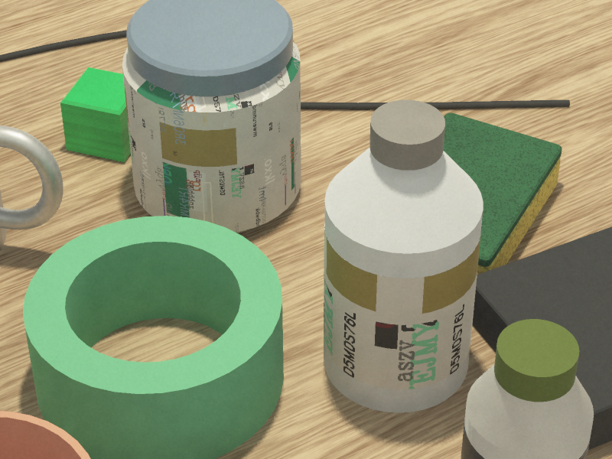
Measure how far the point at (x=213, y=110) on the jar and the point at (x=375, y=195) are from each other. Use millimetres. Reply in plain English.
125 mm or so.
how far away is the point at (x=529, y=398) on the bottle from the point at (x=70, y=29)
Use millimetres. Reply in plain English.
~455 mm
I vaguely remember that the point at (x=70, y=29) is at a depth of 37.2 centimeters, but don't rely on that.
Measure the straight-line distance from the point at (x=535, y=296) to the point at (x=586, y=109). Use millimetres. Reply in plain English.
Roughly 186 mm in a straight line.
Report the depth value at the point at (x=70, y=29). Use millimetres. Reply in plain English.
Somewhere near 913 mm.
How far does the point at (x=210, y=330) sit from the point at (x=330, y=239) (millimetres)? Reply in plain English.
They're about 105 mm apart.
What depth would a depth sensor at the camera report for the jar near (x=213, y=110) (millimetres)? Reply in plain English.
About 714 mm from the camera.
